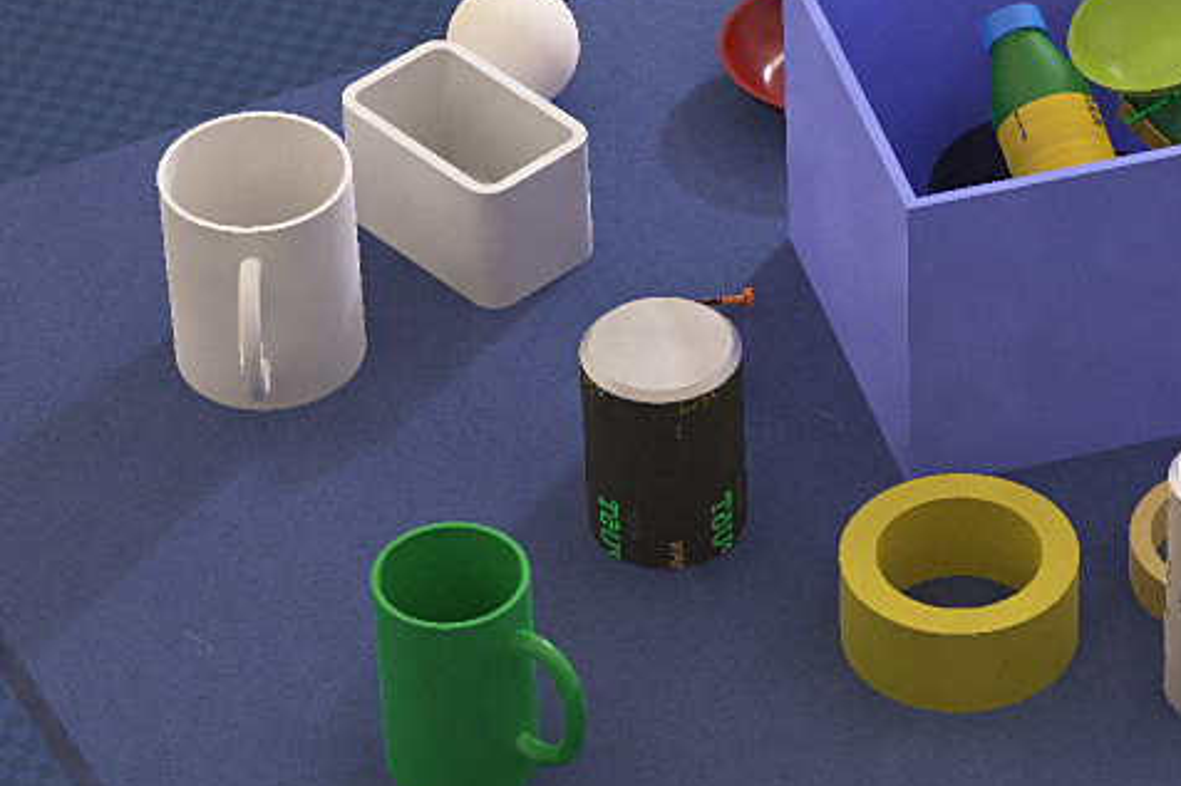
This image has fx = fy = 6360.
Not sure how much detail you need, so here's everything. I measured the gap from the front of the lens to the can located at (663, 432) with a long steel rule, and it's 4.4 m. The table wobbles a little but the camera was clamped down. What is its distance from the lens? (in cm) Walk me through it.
Depth = 440.0 cm (as stated)
Answer: 440.0 cm
